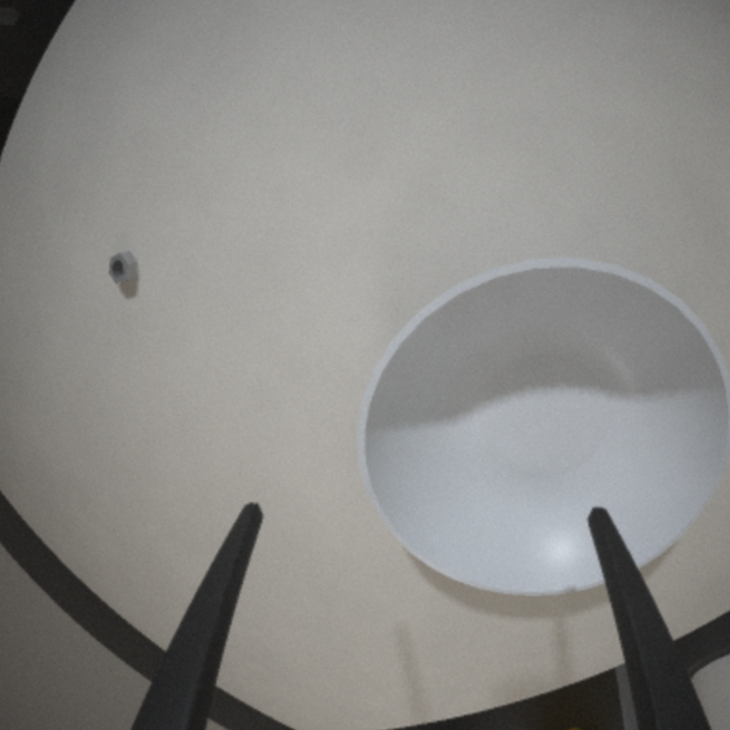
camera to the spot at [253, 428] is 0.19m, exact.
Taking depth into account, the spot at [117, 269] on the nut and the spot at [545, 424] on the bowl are 0.21m apart.
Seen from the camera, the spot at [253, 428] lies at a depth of 0.19m.
